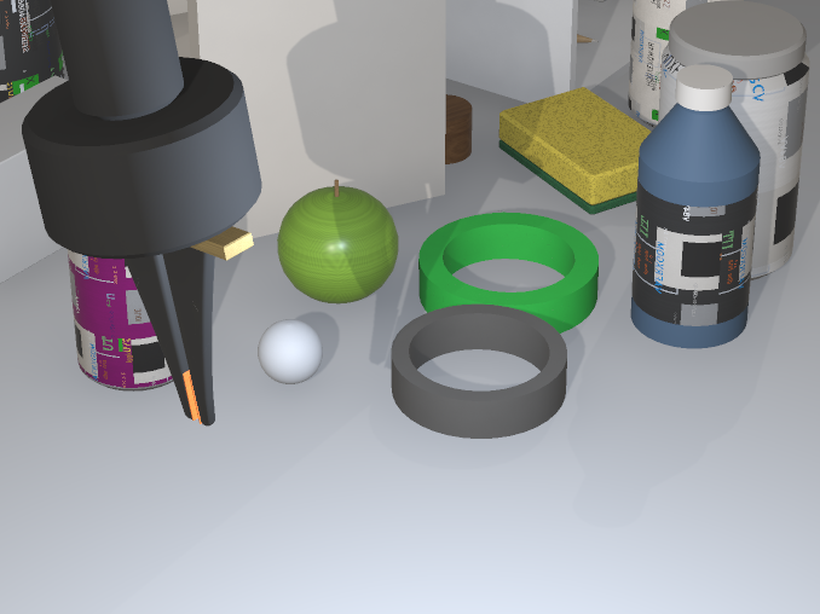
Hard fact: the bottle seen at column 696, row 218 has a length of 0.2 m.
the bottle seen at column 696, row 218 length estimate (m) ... 0.2
